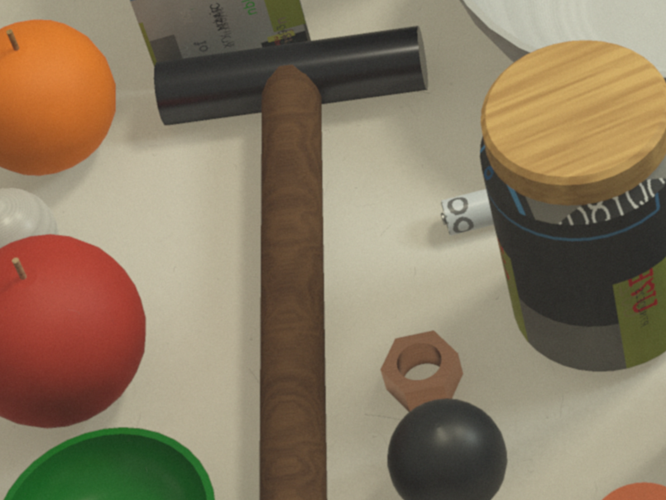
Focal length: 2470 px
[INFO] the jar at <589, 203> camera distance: 32.9 inches.
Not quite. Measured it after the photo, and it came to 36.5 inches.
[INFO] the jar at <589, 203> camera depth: 36.5 inches.
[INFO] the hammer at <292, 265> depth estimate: 41.1 inches.
